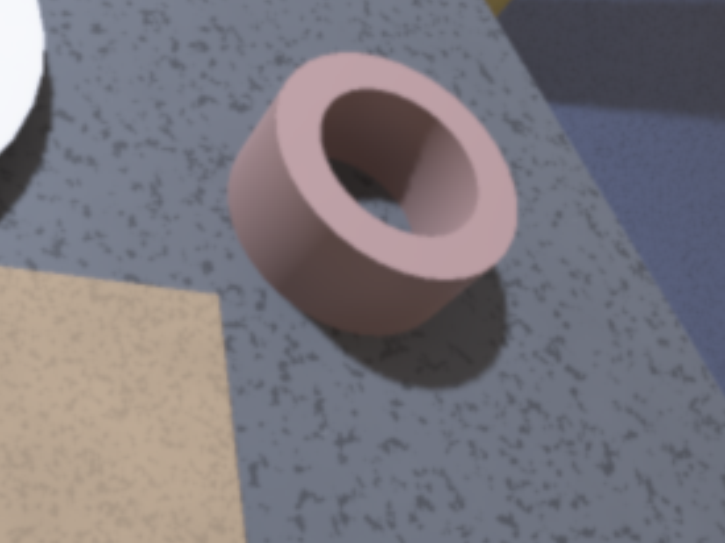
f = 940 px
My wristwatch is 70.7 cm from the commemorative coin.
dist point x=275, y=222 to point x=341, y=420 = 8.4 cm.
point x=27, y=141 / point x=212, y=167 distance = 8.3 cm.
